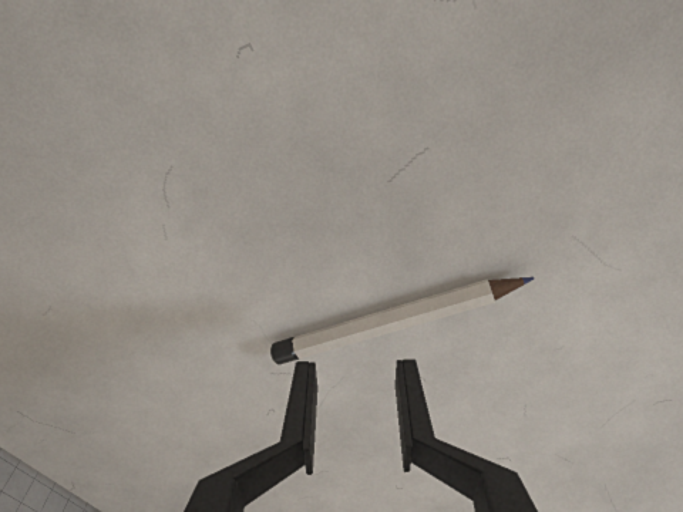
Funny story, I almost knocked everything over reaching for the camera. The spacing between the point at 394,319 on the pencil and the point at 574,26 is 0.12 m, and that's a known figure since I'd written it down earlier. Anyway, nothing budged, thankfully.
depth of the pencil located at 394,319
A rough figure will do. 0.19 m.
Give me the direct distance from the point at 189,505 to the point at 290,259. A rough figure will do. 0.09 m.
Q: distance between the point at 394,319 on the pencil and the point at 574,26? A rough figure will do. 0.12 m.
